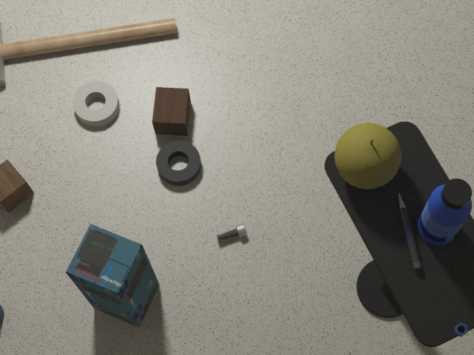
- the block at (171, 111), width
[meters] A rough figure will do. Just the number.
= 0.05
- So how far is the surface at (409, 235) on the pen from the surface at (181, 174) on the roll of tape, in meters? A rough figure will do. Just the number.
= 0.44
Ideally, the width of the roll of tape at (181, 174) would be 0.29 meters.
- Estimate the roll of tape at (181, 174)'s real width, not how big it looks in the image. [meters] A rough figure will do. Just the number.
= 0.07
